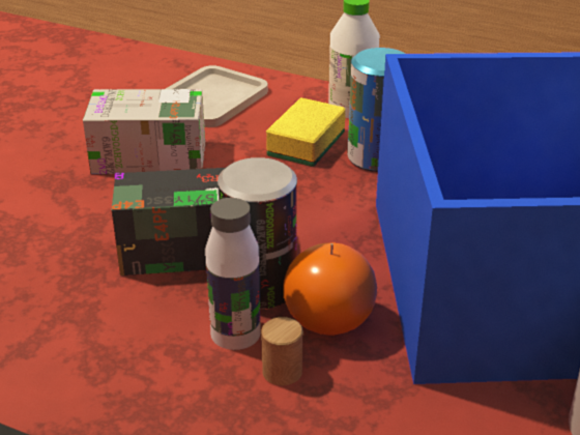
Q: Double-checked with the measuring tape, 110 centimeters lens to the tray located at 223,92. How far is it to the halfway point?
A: 55 centimeters
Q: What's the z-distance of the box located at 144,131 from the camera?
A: 91.8 centimeters
